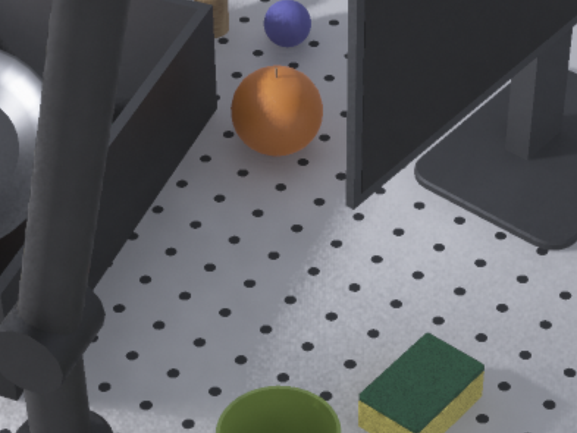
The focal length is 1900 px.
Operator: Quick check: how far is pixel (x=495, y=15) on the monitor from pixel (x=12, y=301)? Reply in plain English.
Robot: Roughly 0.45 metres in a straight line.
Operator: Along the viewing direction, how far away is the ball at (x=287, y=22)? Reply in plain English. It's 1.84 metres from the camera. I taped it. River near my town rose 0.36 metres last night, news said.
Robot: Depth: 1.84 metres.
